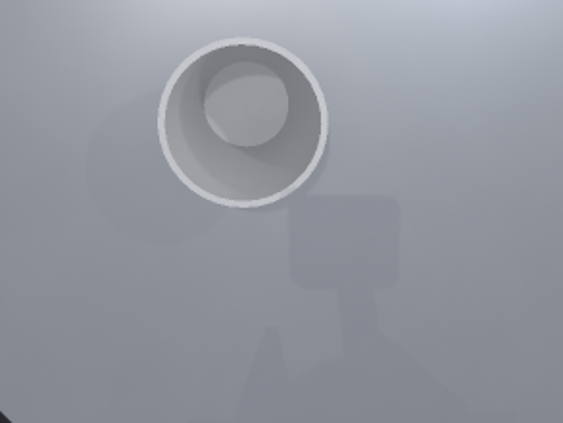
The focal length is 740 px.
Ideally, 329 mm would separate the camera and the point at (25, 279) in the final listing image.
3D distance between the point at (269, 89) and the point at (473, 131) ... 117 mm
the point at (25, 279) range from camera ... 434 mm
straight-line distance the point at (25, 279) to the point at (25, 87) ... 113 mm
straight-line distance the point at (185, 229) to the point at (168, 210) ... 15 mm
